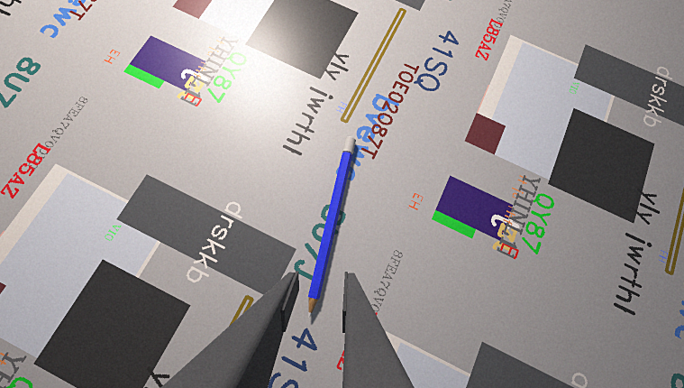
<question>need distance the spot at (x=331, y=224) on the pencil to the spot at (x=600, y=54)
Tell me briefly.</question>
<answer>Around 0.272 metres.</answer>
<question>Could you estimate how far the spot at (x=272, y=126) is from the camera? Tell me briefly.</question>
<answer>Approximately 0.246 metres.</answer>
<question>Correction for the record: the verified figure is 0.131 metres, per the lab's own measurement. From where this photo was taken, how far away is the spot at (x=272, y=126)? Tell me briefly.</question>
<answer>Based on your figure, 0.131 metres.</answer>
